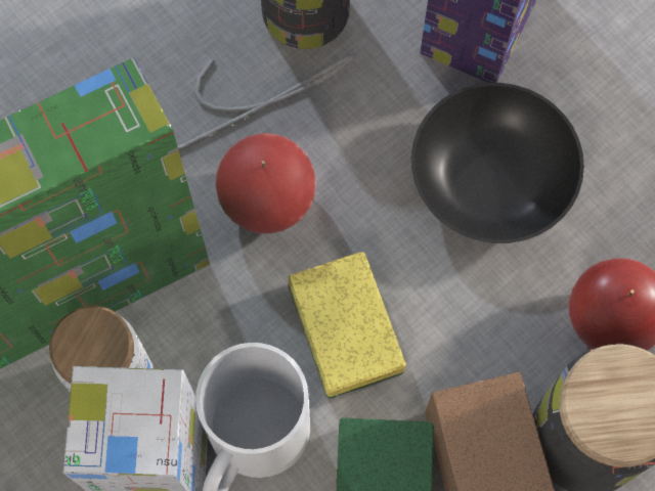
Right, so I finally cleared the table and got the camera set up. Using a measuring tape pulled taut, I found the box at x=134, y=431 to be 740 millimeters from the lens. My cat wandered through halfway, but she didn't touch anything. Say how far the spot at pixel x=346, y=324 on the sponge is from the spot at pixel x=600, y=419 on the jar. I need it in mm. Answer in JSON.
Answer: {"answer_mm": 195}
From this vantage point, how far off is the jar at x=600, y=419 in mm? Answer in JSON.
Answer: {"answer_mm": 795}
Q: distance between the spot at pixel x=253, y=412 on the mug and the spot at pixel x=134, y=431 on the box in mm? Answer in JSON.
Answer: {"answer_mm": 183}
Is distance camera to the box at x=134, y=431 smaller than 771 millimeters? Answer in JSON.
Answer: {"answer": true}
